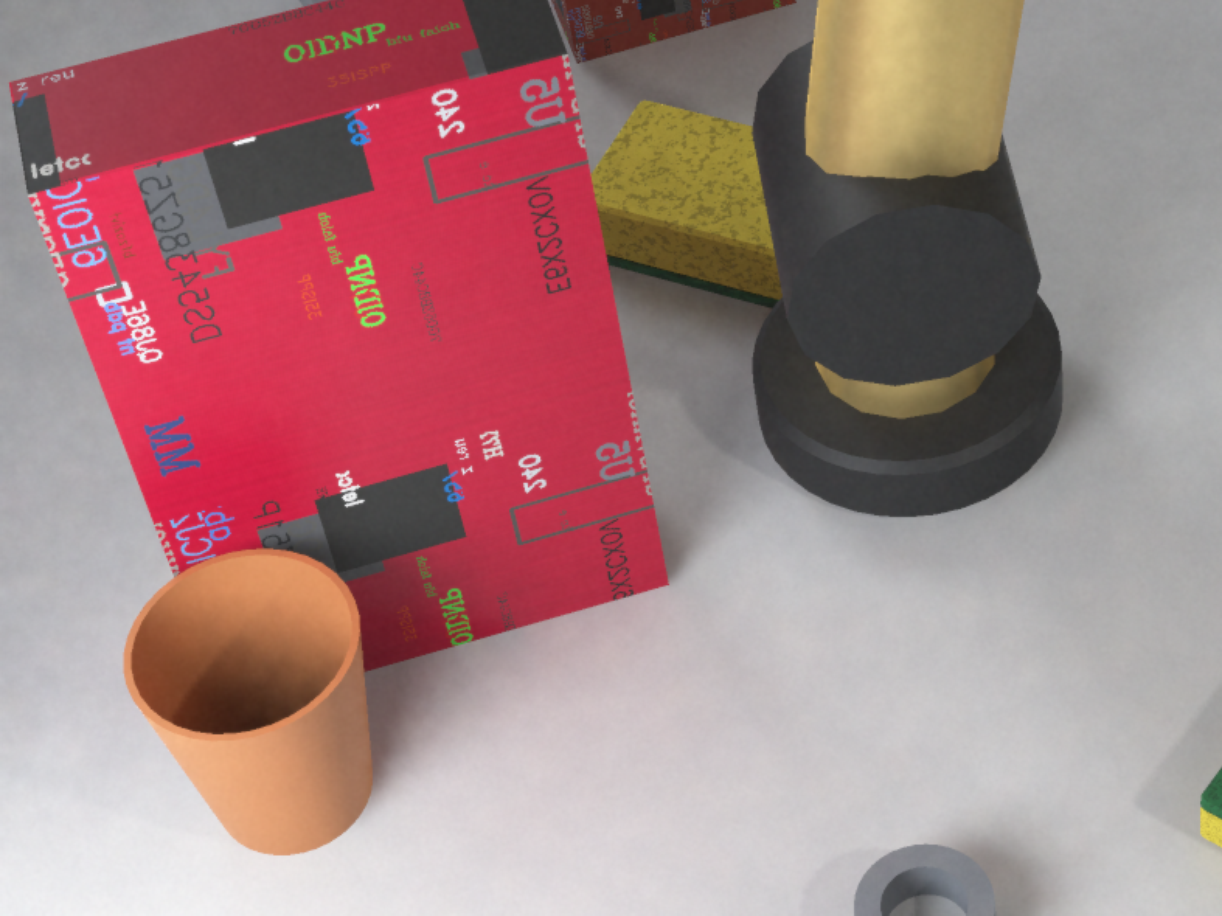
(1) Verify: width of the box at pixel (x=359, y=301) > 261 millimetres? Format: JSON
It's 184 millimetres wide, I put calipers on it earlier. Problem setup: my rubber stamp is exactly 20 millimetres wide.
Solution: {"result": false}
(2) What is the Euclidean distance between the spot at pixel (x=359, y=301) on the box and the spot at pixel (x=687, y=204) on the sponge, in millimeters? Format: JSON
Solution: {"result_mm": 282}
